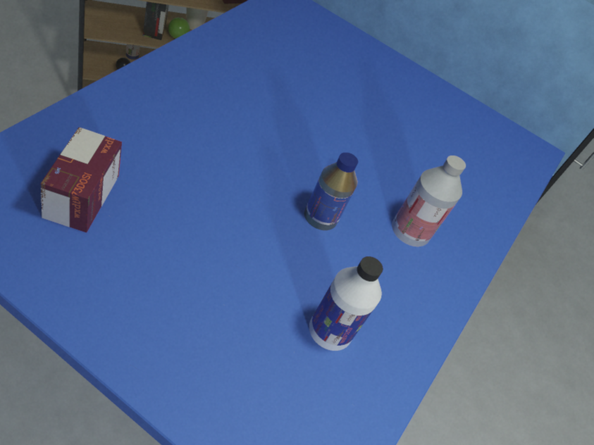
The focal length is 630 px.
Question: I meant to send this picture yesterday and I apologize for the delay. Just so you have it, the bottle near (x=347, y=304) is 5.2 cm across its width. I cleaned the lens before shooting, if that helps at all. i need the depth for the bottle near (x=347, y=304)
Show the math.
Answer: Actual span ≈ 5.2 cm (your figure)
Edges: (328, 289), (369, 316)
Span in the image = √((369 - 328)² + (316 - 289)²) = 49 px
Distance = focal length × actual span / span in the image = 630 × 5.2 / 49 = 66.9 cm
